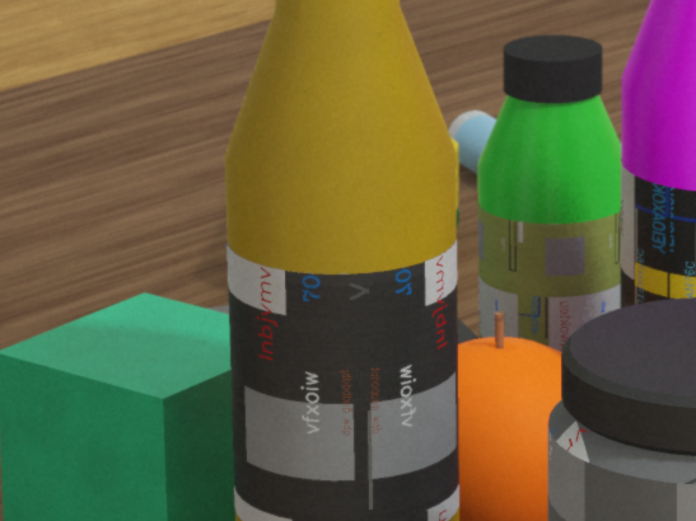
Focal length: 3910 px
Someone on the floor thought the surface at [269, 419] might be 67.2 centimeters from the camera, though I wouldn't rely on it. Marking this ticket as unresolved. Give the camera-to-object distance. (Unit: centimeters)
101.6
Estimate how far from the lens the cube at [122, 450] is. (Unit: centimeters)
107.7
